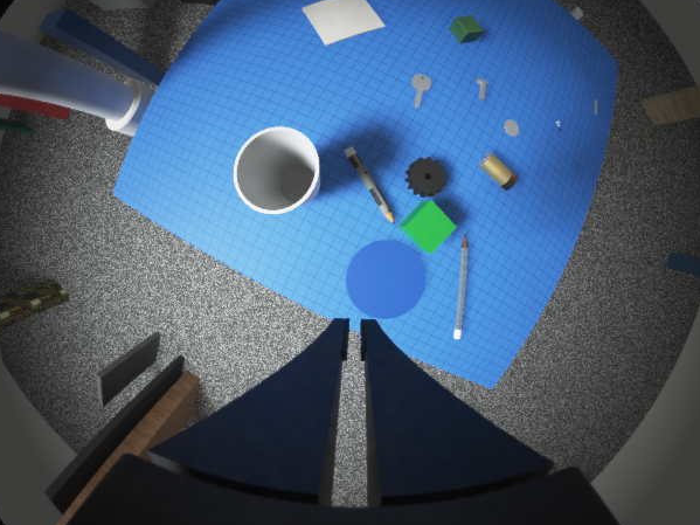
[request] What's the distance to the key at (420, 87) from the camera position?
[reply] 29.2 cm
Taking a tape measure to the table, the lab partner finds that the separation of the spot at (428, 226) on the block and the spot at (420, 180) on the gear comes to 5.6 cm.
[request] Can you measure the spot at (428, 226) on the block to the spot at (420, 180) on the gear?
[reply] 5.6 cm
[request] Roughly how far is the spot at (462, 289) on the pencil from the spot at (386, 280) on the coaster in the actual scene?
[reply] 10.1 cm
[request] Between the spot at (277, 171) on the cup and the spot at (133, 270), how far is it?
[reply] 153.4 cm
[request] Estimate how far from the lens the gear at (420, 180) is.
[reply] 29.5 cm
